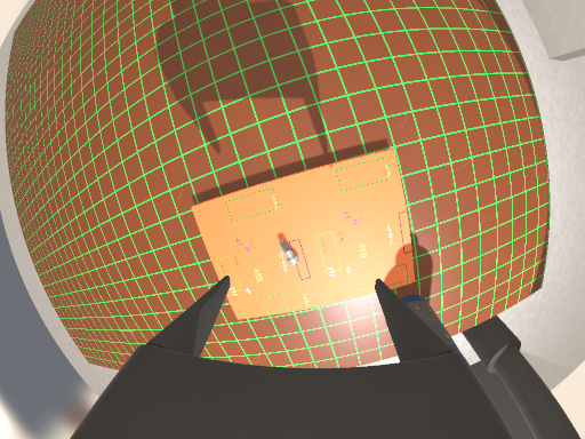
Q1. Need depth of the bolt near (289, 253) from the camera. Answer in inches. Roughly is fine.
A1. 10 in

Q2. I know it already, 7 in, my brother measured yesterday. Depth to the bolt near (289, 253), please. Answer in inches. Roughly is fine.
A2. 7 in

